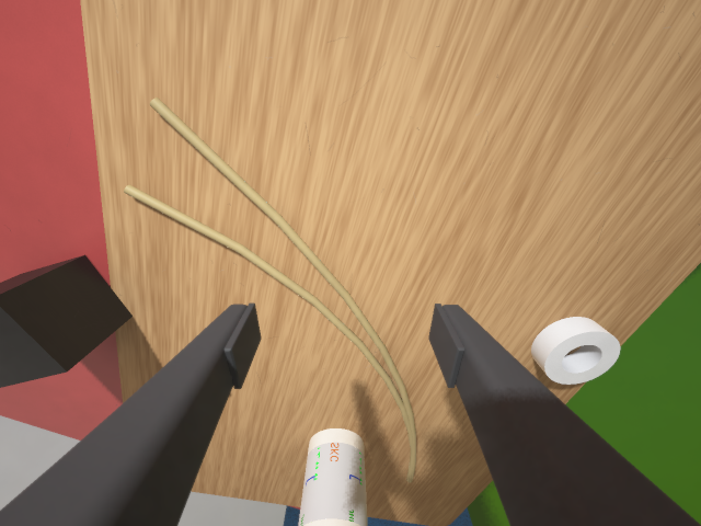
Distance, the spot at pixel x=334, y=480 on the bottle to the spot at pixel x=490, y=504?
471 mm
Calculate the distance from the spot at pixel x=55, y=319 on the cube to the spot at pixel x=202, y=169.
138 mm
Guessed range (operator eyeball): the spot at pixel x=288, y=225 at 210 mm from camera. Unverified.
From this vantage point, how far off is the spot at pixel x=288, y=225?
192 mm
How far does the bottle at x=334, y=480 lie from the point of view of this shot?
253 mm
